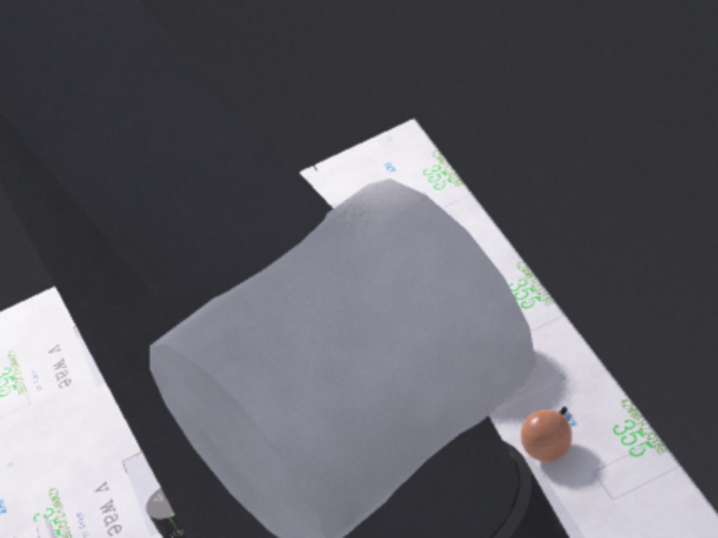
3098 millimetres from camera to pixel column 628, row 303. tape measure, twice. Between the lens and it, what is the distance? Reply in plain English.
3098 millimetres.
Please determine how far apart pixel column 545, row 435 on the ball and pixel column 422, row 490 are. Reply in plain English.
825 millimetres
